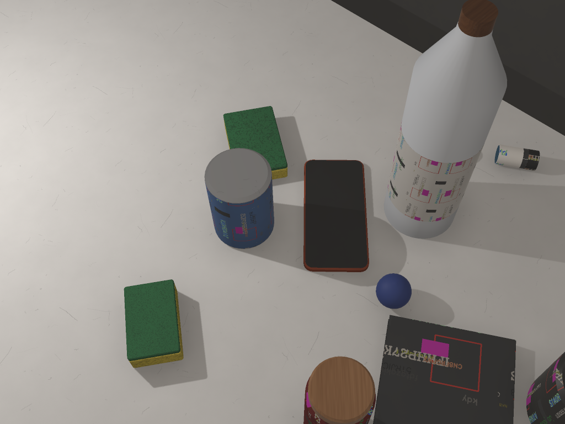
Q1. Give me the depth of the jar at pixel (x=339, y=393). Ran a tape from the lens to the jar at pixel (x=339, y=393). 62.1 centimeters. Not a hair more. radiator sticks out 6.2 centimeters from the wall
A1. 62.1 centimeters

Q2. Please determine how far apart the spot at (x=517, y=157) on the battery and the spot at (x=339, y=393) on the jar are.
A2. ~50.7 centimeters

